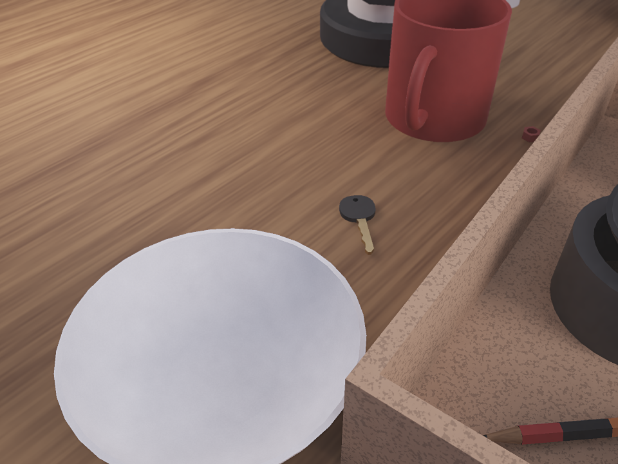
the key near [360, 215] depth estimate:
41.4 cm
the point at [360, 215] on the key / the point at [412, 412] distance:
20.7 cm
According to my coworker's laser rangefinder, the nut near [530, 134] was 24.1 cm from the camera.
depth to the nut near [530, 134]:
24.1 cm
